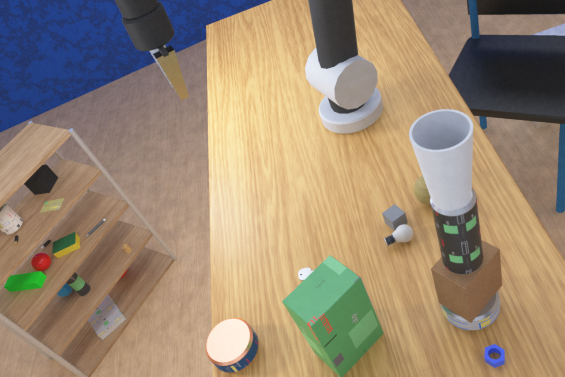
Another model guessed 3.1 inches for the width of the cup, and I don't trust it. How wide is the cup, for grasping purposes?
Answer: 2.2 inches
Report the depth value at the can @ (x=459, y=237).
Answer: 25.5 inches
